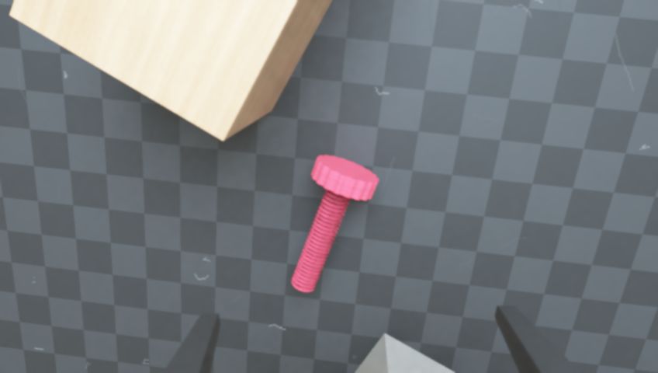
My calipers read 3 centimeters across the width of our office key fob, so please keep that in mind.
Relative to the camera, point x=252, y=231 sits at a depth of 18.2 centimeters.
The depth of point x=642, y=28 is 15 centimeters.
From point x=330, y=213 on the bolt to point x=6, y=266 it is 15.3 centimeters.
